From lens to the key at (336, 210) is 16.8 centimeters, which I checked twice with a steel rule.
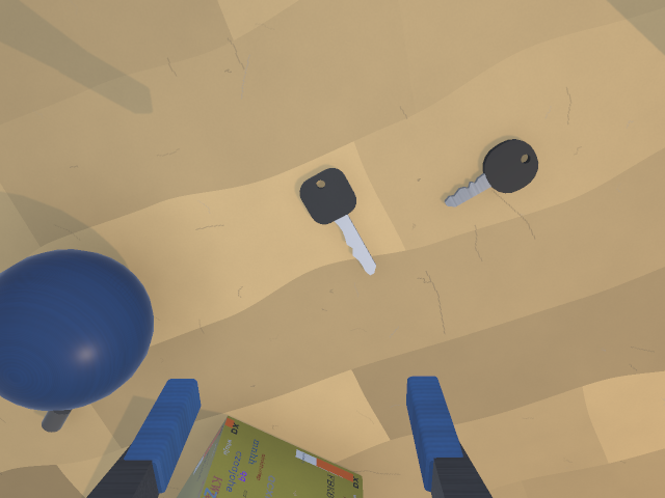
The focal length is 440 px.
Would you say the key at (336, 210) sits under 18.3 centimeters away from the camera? yes
